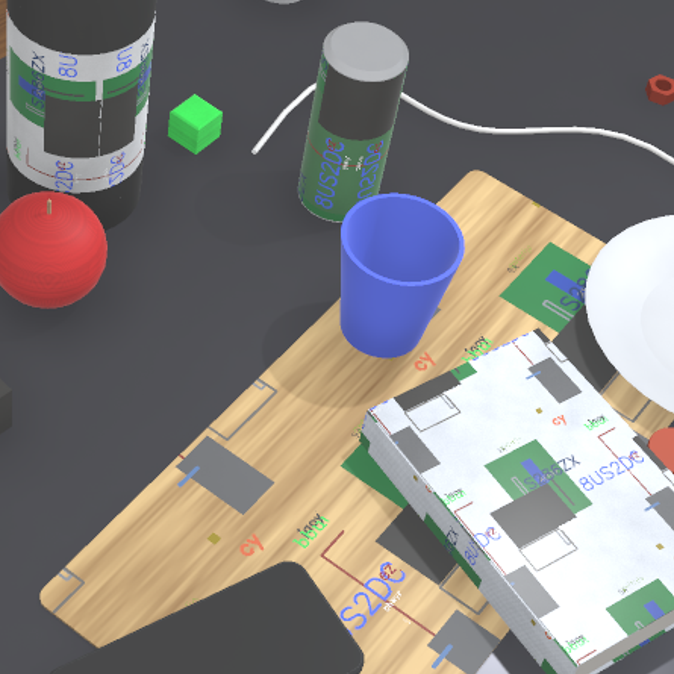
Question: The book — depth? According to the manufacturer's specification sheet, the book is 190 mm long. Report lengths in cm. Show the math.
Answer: True size = 19.0 cm (given)
Opposite edges: (451, 370), (662, 633)
Apparent size = √((662 - 451)² + (633 - 370)²) = 337 px
Focal length ≈ 1780 px
Depth = focal length × true size / apparent size = 1780 × 19.0 / 337 = 100.4 cm
